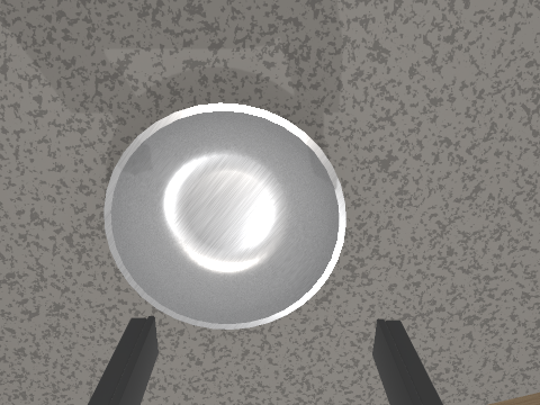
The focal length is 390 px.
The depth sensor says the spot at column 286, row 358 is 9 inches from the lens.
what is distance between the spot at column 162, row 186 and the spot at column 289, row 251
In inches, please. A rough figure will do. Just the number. 3
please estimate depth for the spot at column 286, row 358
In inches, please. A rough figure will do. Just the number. 9
